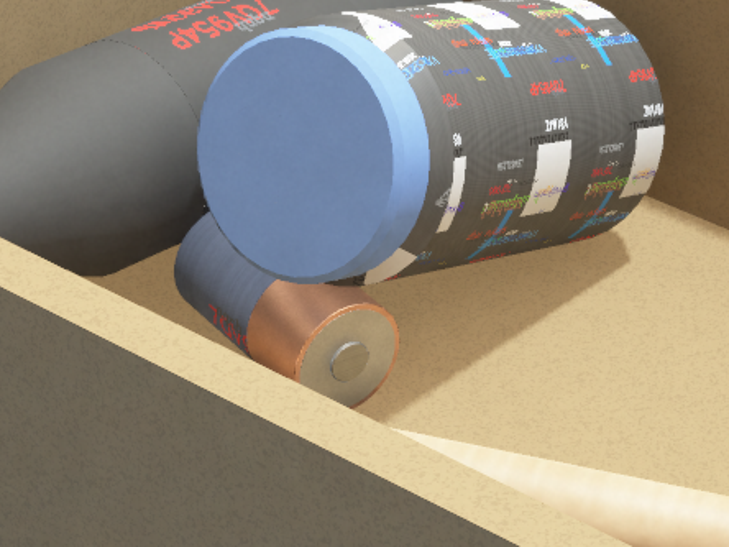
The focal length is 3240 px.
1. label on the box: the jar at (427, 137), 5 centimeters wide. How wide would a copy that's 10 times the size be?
50 centimeters
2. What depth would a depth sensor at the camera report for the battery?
61.3 centimeters
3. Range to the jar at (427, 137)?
59.1 centimeters
